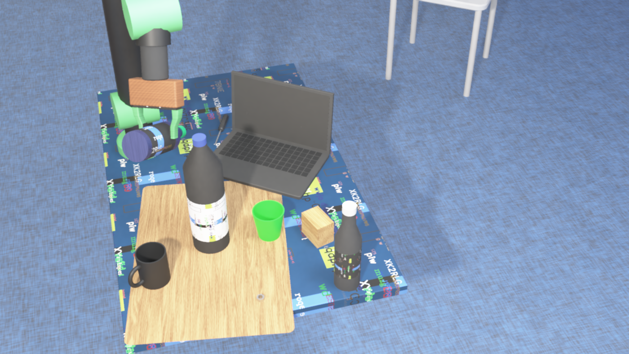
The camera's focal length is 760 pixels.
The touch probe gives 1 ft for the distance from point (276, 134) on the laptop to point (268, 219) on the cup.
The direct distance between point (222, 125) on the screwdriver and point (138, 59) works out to 1 ft.
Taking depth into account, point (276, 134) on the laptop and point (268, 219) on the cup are 1 ft apart.
